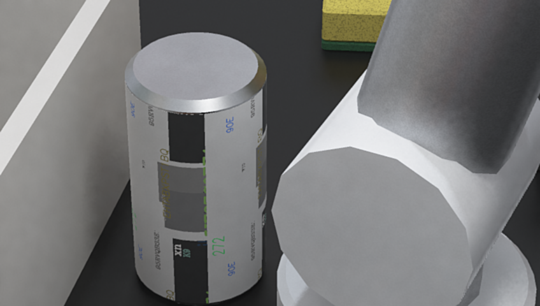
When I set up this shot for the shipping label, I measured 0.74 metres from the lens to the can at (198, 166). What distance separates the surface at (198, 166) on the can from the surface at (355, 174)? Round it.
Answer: Straight line: 0.09 metres.
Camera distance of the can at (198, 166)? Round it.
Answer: No need to estimate: it's 0.74 metres.
